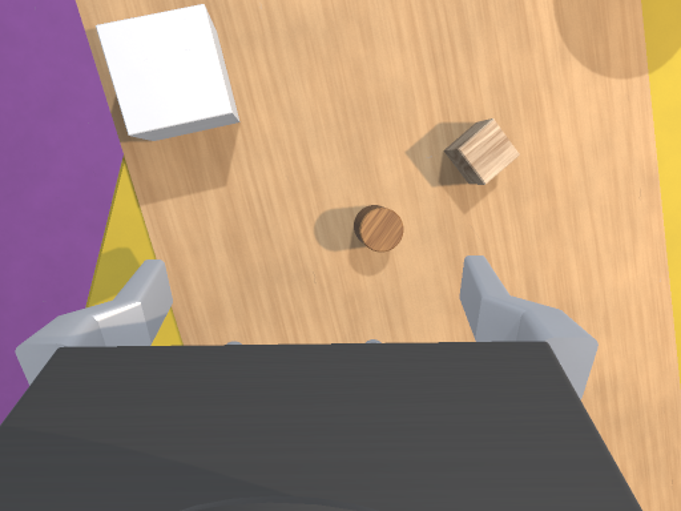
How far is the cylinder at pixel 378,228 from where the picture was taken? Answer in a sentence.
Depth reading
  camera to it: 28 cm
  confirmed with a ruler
The depth at the cylinder at pixel 378,228 is 28 cm.

